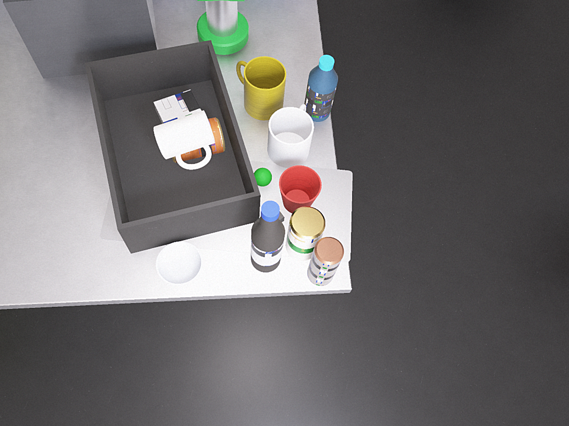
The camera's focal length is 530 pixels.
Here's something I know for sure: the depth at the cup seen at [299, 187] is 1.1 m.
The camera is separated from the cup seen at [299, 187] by 1.1 m.
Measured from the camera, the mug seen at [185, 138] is 0.993 m away.
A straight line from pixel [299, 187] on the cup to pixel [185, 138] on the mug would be 0.254 m long.
